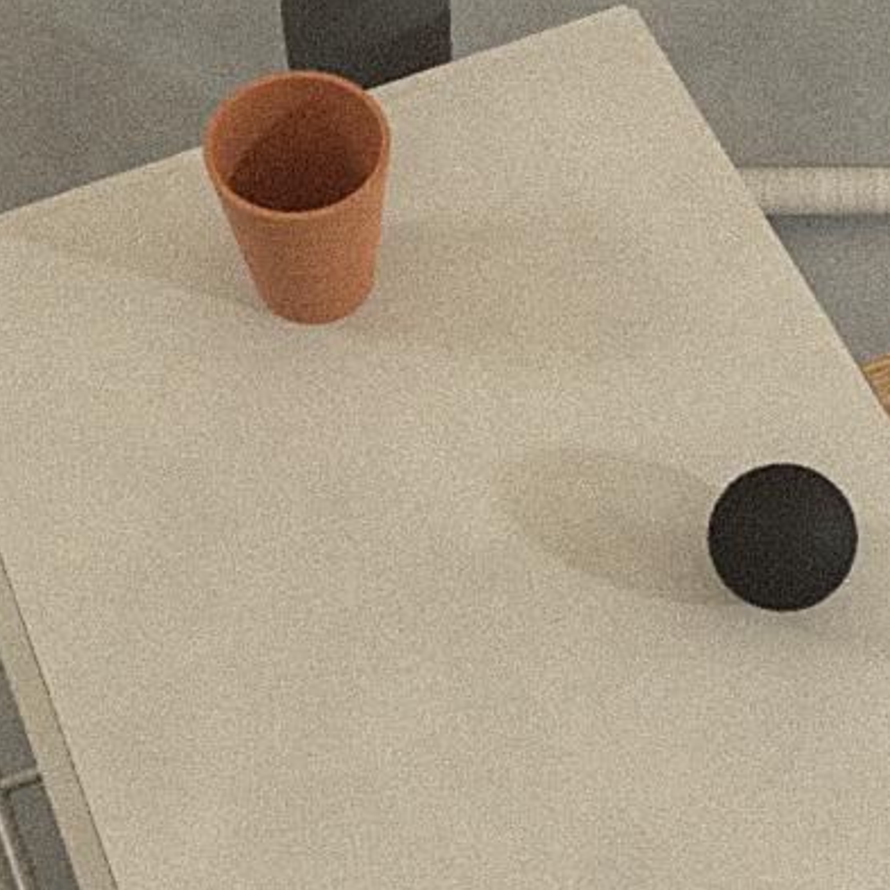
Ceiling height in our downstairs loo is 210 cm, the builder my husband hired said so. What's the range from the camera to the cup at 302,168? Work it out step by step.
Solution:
True size ≈ 5.8 cm
Endpoints: (218, 197), (383, 197)
Apparent size = 383 - 218 = 165 px
Focal length ≈ 2090 px
Distance = focal length · true size / apparent size = 2090 · 5.8 / 165 = 73.5 cm
